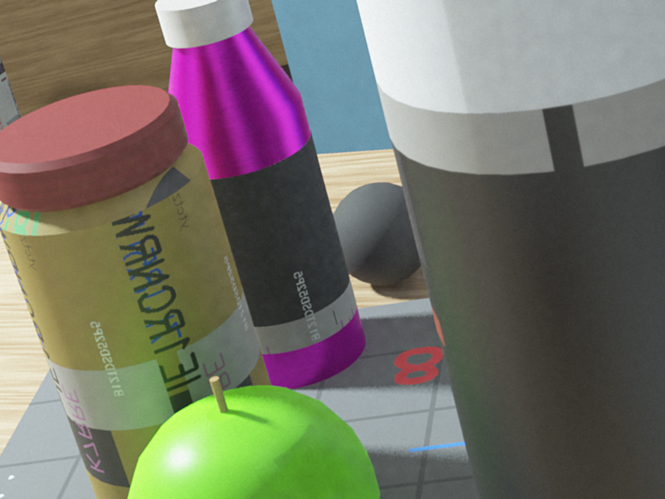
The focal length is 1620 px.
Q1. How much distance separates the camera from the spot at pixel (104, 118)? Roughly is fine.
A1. Roughly 46 cm from the viewpoint.

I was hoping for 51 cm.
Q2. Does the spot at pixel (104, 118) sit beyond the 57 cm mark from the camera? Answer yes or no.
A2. No

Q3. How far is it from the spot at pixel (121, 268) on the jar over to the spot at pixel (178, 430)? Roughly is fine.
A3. Somewhere around 5 cm.

